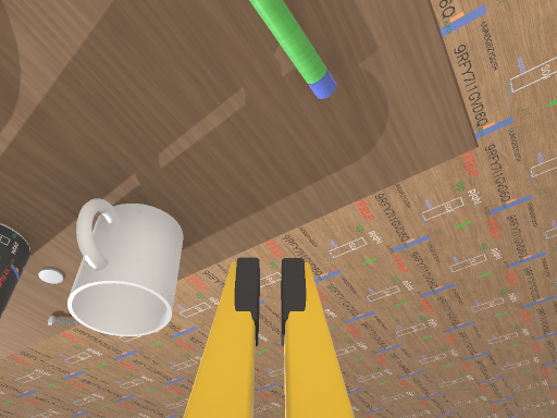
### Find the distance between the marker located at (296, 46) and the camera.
Around 25.5 centimetres.

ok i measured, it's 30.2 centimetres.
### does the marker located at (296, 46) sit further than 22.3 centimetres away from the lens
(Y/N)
Y.

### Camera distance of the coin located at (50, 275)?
Depth: 49.1 centimetres.

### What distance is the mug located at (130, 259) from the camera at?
It's 37.4 centimetres away.

